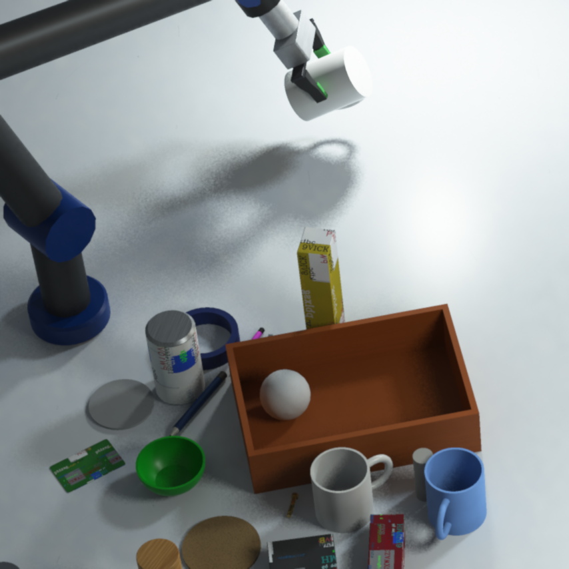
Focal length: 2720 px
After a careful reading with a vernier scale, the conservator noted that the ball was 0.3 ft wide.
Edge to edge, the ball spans 0.3 ft.
